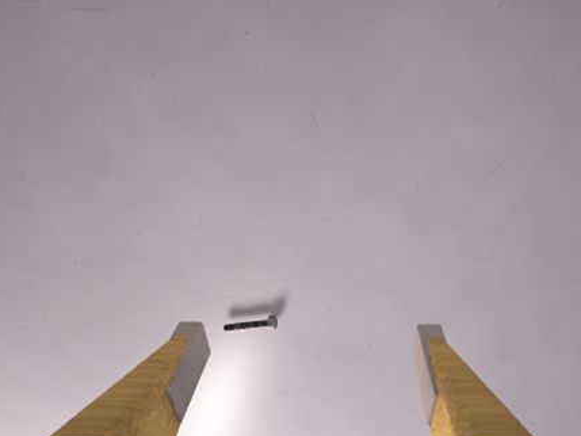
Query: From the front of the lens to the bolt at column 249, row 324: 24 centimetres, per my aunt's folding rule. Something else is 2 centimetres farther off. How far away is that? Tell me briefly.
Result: That would be 26 centimetres.
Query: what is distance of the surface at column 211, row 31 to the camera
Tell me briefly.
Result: The camera sees the surface at column 211, row 31 at a depth of 15.7 centimetres.
